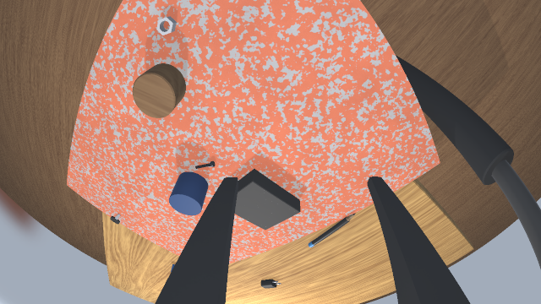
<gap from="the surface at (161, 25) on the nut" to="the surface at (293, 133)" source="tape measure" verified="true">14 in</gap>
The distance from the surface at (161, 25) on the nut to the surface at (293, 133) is 14 in.
